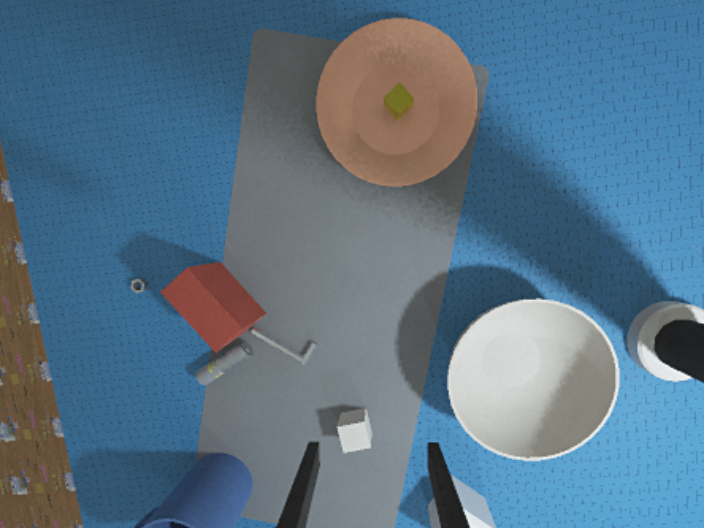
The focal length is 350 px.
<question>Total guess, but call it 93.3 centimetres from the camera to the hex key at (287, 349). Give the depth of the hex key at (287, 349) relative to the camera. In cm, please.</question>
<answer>About 43 centimetres.</answer>
